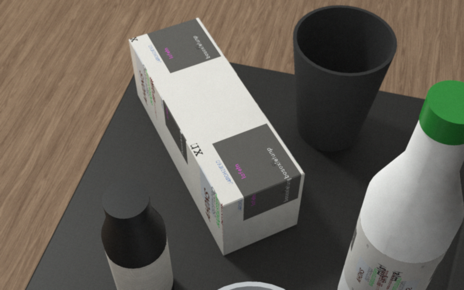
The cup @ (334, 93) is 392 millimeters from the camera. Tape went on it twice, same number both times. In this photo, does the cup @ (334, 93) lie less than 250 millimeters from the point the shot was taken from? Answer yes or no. no
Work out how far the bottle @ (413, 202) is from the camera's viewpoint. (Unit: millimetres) 275 millimeters
